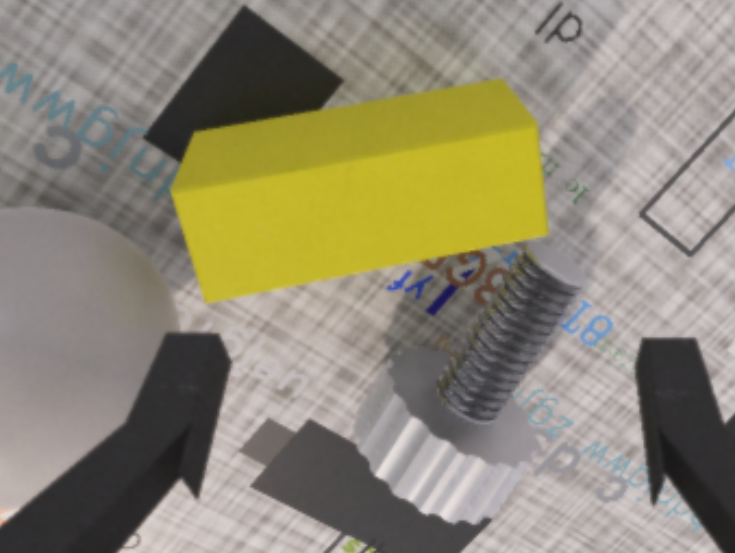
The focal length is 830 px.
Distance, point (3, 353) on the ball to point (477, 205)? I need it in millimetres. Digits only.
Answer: 99
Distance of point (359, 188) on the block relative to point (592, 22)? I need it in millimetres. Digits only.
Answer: 80
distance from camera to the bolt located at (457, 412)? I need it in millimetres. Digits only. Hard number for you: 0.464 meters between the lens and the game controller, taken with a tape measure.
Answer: 222
